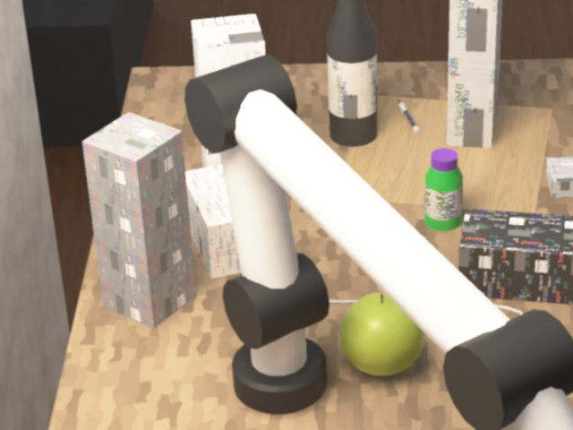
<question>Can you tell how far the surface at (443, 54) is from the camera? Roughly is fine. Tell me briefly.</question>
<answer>The camera is 3.6 m from the surface at (443, 54).</answer>
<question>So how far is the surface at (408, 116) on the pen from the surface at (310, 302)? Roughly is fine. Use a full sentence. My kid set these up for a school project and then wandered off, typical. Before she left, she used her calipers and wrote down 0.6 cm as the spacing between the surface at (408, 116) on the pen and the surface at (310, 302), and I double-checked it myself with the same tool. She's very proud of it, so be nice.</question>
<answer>I think there's been a mix-up: it looks like 0.6 m, not 0.6 cm.</answer>
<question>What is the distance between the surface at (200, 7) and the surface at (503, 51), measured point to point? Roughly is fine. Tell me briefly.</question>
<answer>It comes to 0.8 m.</answer>
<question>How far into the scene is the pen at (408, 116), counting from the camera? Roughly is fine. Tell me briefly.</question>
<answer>That's 1.9 m.</answer>
